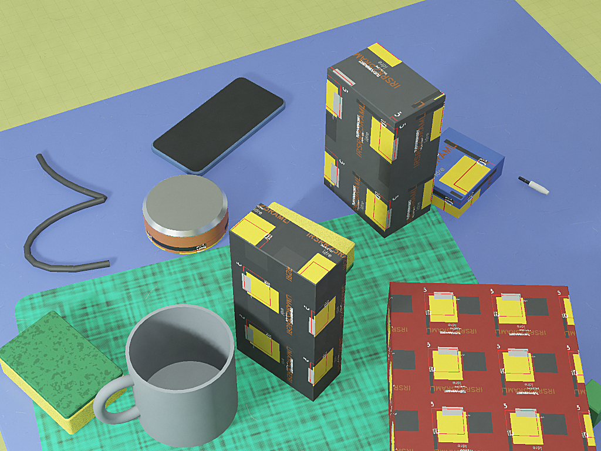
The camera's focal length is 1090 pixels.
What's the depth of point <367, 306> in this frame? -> 104.5 cm
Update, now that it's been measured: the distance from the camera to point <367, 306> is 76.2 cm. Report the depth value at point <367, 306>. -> 76.2 cm
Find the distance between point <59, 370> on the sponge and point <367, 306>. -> 21.4 cm
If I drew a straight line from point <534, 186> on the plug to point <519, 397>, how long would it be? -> 22.5 cm
